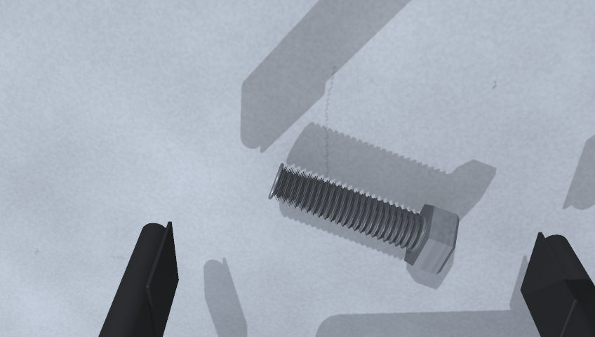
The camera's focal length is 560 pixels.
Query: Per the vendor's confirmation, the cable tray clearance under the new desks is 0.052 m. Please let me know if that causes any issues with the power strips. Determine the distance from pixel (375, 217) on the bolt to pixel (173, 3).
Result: 0.056 m.
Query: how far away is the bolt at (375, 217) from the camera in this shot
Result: 0.11 m.
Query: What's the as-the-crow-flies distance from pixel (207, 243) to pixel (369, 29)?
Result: 0.061 m.
